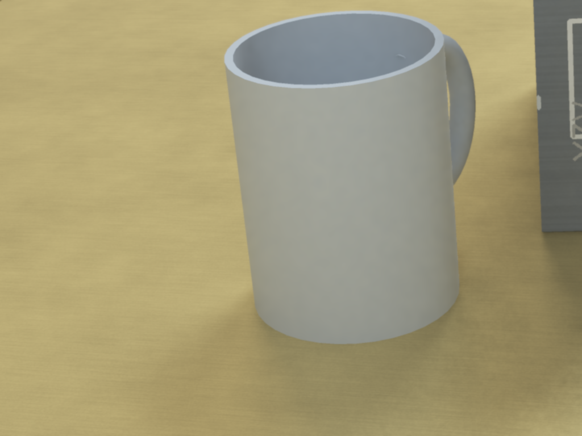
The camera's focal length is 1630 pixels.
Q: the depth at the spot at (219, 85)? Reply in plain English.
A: I'd say 32.2 in.
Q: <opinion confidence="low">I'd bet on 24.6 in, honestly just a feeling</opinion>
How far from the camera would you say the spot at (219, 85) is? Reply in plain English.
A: Roughly 32.2 in from the viewpoint.
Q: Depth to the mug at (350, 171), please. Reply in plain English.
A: Somewhere near 21.5 in.
